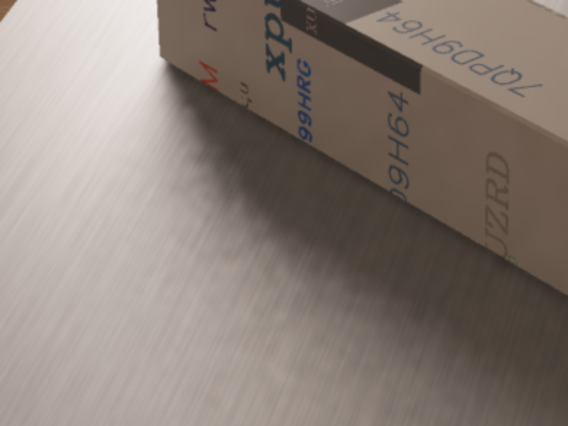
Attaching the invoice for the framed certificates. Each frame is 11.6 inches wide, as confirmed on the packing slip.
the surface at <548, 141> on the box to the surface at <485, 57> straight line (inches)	1.4
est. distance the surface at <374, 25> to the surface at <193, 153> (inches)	2.2
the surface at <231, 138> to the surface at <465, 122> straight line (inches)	3
